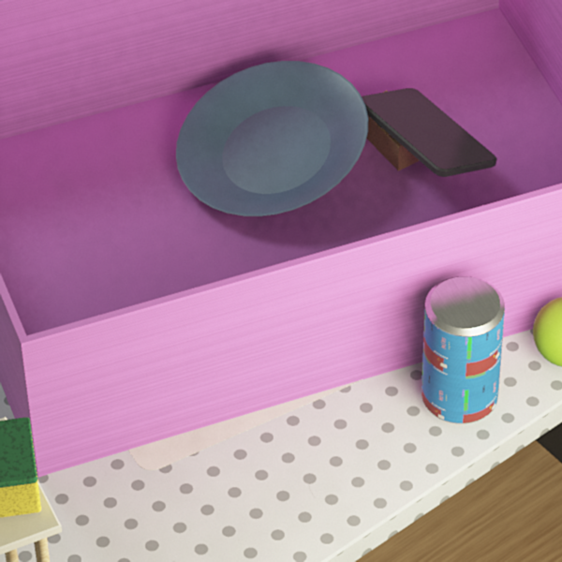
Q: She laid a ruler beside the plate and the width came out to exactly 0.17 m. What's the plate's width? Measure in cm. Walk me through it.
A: True size ≈ 17.0 cm (from the question)
Answer: 17.0 cm
